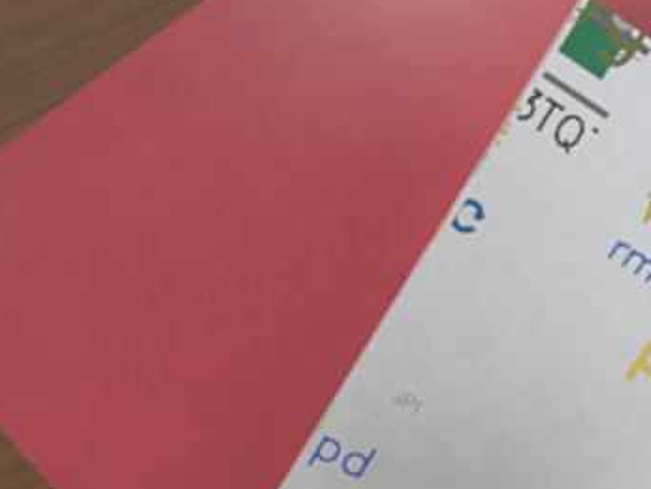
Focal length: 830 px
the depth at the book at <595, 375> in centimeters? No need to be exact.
21
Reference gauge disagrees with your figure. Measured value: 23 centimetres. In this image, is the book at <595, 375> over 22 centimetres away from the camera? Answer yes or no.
Yes
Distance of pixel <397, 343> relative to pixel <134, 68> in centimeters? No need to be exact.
10
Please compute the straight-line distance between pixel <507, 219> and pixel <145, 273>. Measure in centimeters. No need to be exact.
11
